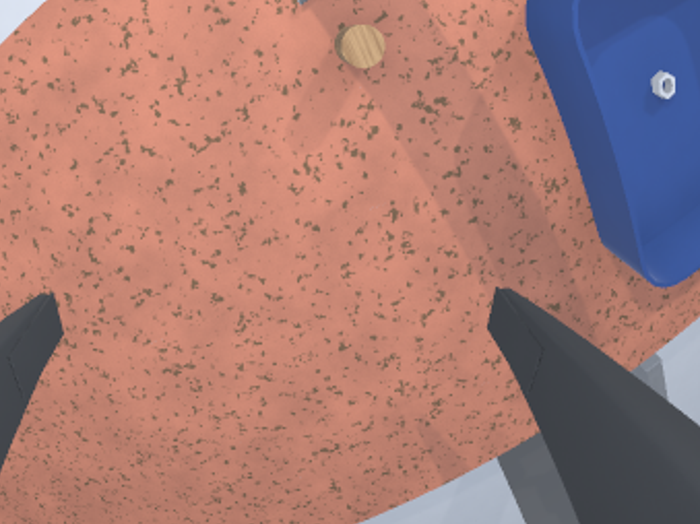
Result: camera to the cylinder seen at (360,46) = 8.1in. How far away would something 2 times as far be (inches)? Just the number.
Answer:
16.2
